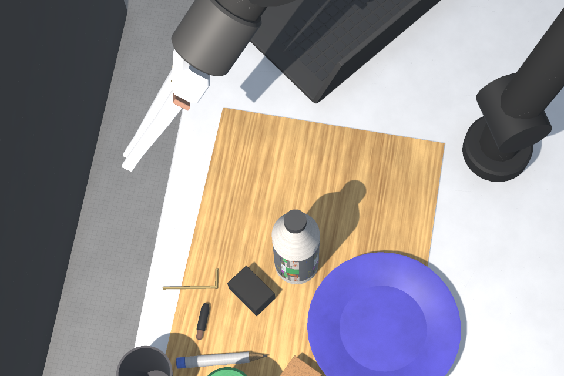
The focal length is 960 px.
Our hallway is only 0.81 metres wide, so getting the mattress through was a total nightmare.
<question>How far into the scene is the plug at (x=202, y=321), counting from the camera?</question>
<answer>About 1.43 metres from the camera.</answer>
